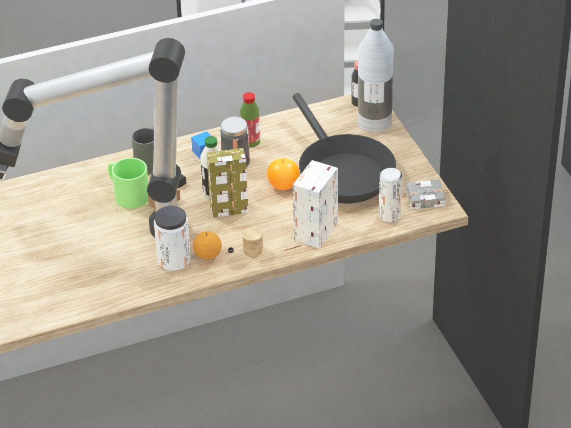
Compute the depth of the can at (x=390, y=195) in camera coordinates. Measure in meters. 4.1
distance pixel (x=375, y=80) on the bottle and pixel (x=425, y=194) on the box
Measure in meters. 0.3
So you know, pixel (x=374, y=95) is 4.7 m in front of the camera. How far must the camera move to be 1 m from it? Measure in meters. 3.7
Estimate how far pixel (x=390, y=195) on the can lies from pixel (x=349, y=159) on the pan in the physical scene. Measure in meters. 0.3
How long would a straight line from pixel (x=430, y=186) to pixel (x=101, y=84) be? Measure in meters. 0.9
